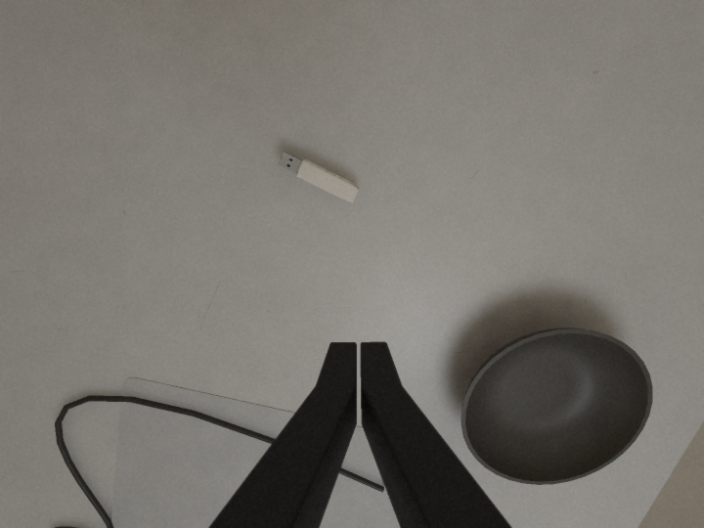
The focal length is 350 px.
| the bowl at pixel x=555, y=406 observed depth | 0.255 metres |
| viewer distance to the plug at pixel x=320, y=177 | 0.199 metres |
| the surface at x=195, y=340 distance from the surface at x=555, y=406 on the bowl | 0.267 metres |
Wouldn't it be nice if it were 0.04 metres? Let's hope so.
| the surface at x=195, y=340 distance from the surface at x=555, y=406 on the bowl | 0.267 metres |
